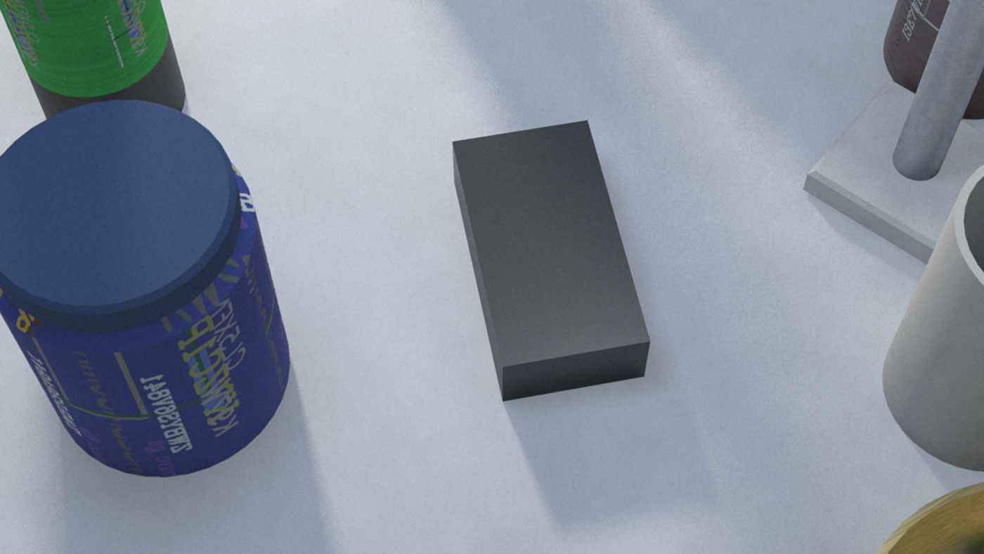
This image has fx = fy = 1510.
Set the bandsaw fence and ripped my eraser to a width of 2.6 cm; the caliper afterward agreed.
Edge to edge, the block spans 6 cm.
